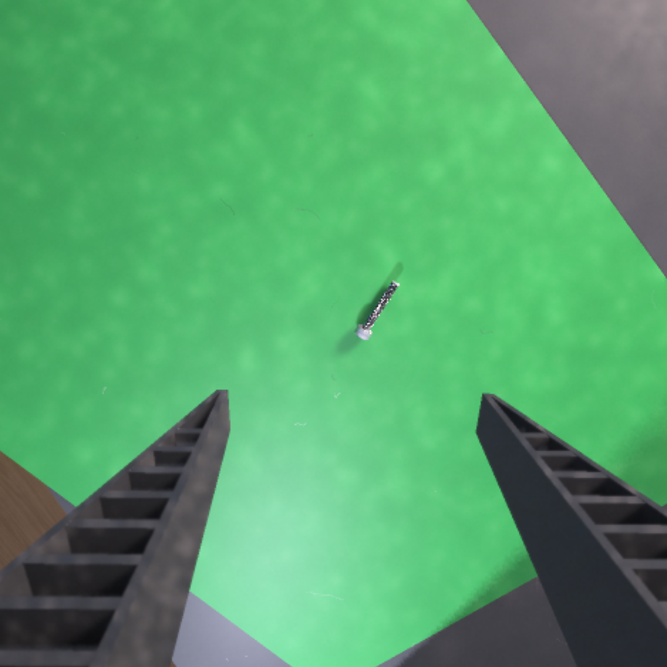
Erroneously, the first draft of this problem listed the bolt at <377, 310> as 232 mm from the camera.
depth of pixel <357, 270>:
254 mm
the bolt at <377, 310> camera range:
256 mm
